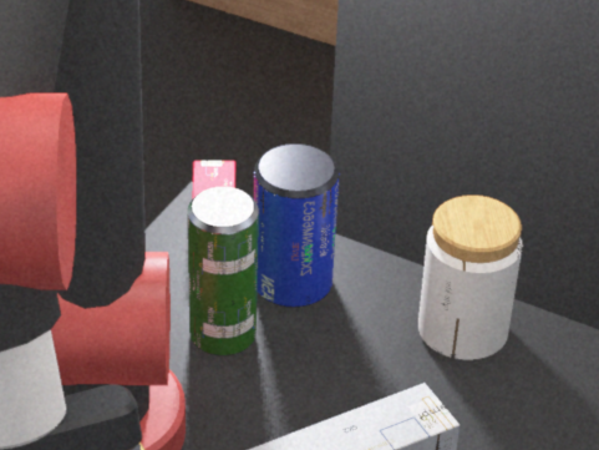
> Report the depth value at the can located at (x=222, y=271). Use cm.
117.8 centimetres
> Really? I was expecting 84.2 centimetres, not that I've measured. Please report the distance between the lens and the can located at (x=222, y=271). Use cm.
117.8 centimetres
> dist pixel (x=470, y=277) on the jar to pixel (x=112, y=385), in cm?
43.6 centimetres
